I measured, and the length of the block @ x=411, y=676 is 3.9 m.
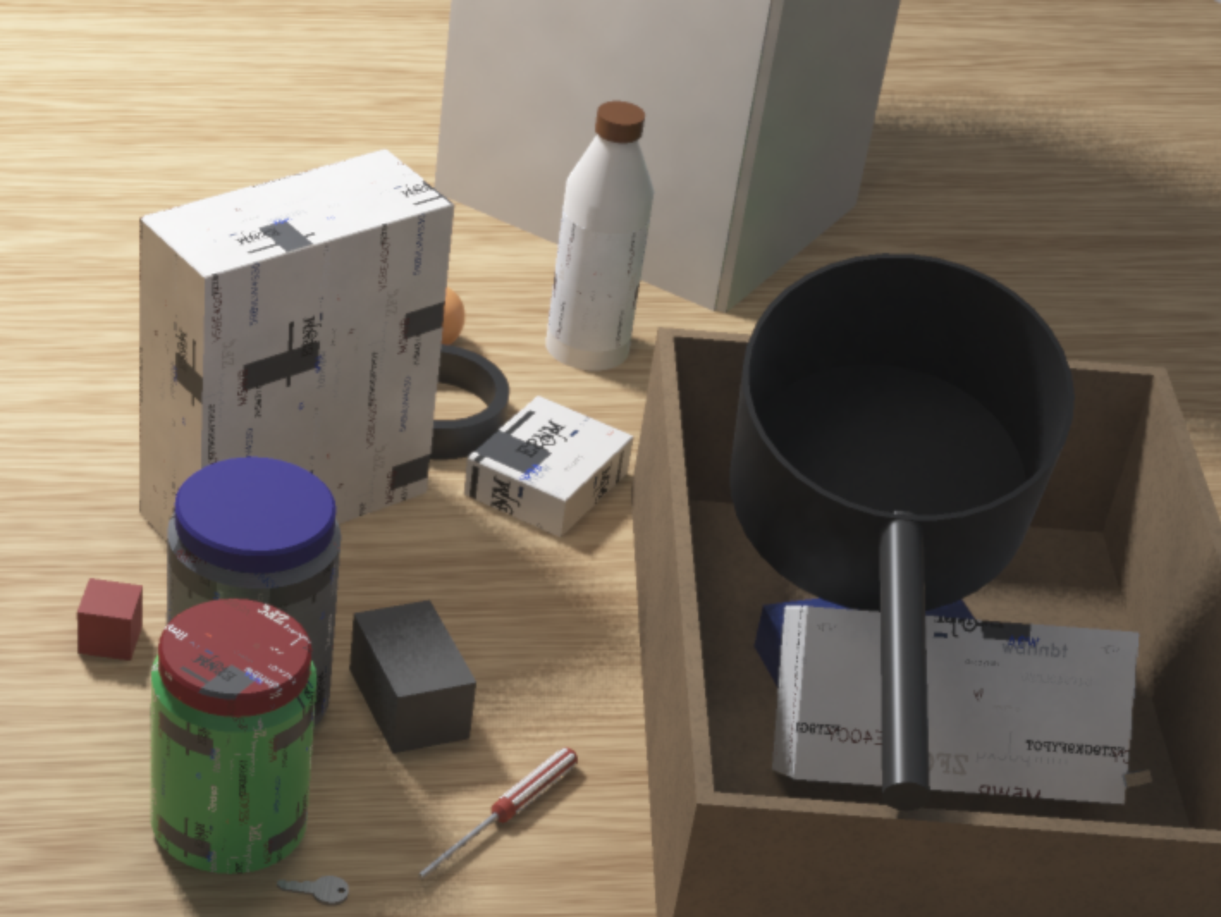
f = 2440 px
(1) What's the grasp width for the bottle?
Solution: 0.05 m
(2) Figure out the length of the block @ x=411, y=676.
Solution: 3.9 m can't be right. It looks like about 0.08 m.
